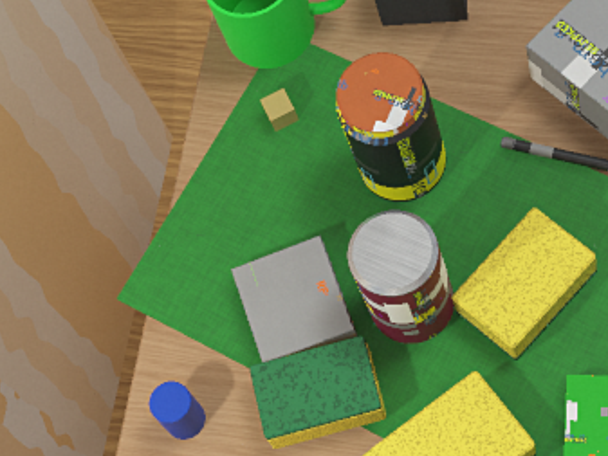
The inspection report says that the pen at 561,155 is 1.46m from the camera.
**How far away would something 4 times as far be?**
5.84m

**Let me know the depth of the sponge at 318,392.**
1.4m

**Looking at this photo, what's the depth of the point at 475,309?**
1.4m

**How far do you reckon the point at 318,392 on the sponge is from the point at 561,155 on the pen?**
0.27m

